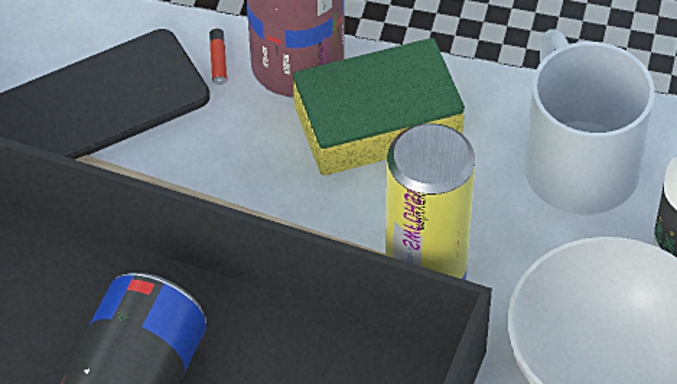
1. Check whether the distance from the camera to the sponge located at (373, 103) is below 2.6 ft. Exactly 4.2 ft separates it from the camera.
No.
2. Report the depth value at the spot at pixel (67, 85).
4.3 ft.
